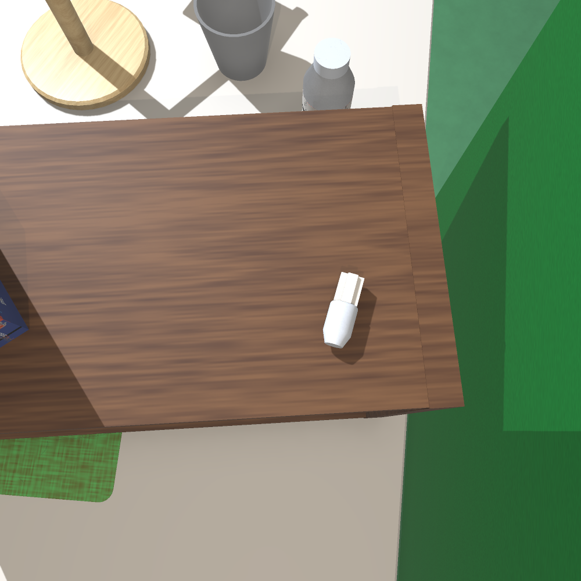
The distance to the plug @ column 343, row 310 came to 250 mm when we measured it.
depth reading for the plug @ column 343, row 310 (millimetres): 250
